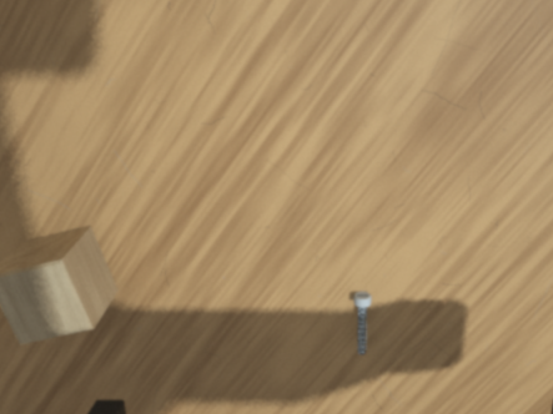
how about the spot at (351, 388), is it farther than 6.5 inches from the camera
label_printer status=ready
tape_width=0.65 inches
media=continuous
yes

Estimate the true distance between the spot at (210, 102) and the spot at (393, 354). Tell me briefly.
Around 4.2 inches, point to point.

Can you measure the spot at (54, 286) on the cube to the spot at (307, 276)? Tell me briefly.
Straight line: 3.1 inches.

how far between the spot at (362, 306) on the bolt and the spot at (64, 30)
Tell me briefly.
It comes to 4.9 inches.

